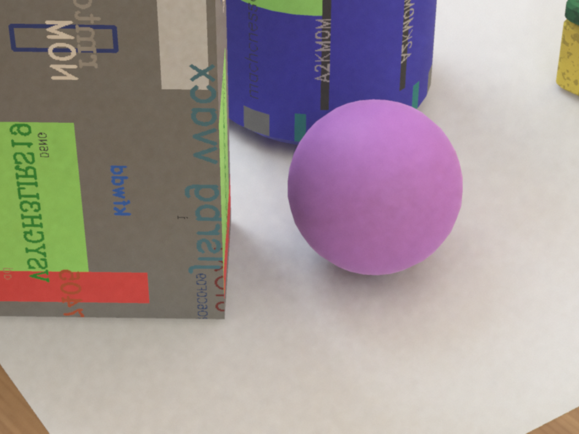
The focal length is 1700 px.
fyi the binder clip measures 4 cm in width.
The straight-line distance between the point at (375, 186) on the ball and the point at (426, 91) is 9 cm.
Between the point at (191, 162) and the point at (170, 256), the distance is 3 cm.
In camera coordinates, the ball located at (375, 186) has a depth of 42 cm.
